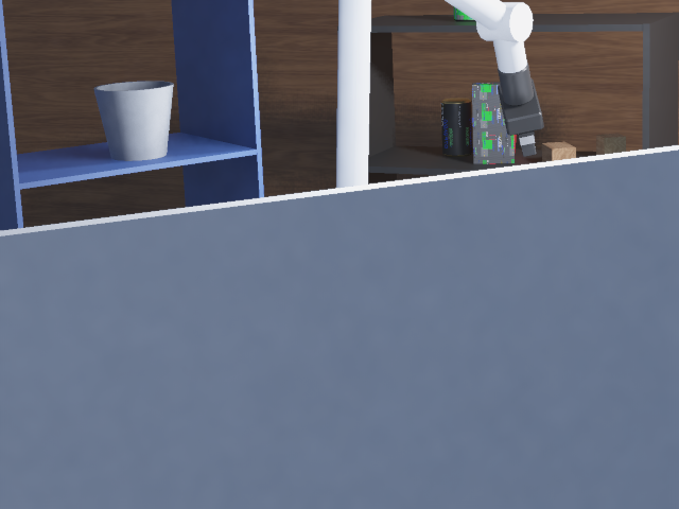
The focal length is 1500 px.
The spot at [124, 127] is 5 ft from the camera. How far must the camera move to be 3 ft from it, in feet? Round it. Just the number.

2

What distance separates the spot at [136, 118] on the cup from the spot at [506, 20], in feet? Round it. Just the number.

2

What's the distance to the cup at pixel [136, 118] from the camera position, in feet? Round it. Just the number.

5

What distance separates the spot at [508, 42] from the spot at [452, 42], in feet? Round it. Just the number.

6

